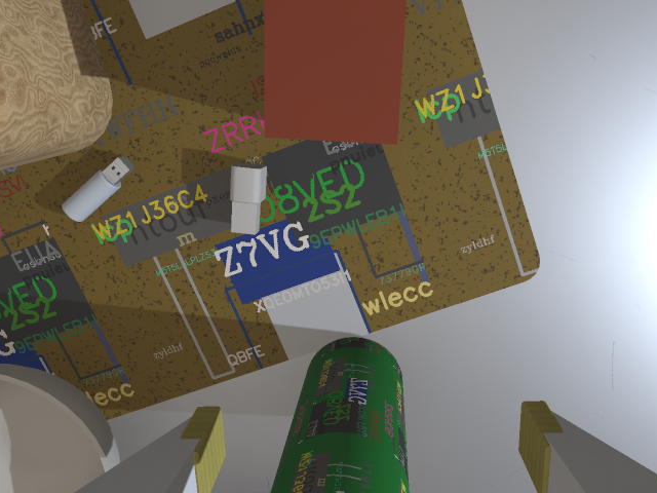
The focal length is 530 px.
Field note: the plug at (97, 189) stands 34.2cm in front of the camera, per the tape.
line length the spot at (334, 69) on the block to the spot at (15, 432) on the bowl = 36.2cm
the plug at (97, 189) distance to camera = 34.2cm
